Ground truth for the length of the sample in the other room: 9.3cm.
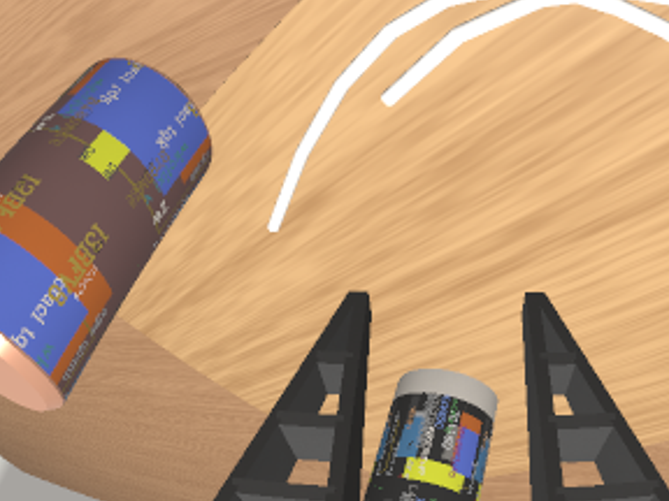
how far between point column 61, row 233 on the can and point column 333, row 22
Approx. 10.7cm
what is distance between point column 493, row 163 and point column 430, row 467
Approx. 16cm
